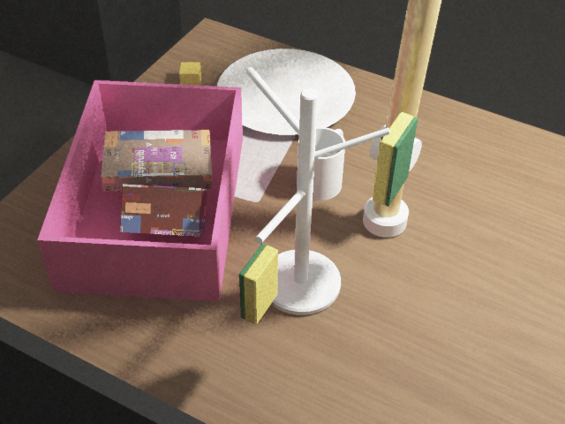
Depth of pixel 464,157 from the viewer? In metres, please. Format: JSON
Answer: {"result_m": 1.52}
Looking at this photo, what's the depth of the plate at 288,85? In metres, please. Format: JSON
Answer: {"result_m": 1.65}
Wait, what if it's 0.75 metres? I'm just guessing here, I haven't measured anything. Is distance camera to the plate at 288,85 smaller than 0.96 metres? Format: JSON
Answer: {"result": false}
